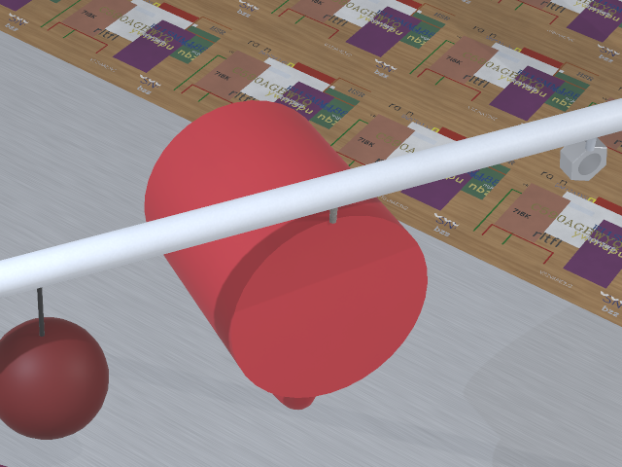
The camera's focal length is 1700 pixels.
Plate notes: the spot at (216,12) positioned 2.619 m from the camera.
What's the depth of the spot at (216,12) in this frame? 2.619 m.
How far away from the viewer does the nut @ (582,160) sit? 0.664 m.
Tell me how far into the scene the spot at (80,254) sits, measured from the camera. 0.559 m.
